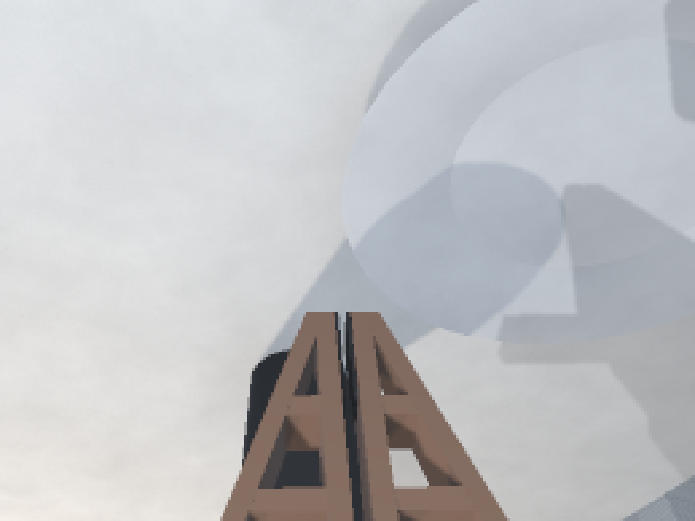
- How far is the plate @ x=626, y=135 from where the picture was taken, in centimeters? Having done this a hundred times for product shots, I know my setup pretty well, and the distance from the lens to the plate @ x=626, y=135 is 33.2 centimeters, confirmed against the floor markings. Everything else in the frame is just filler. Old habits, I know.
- 33.2 centimeters
